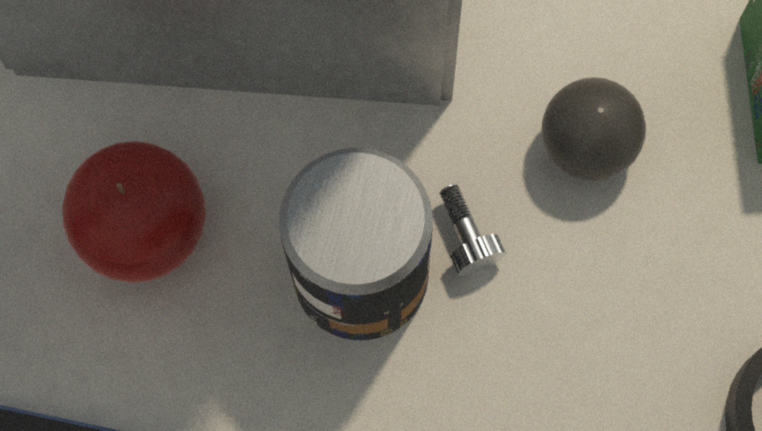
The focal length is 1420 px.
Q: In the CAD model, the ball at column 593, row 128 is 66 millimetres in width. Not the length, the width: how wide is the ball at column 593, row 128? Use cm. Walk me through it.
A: Actual size ≈ 6.6 cm (from the question)
So the width is 6.6 cm.
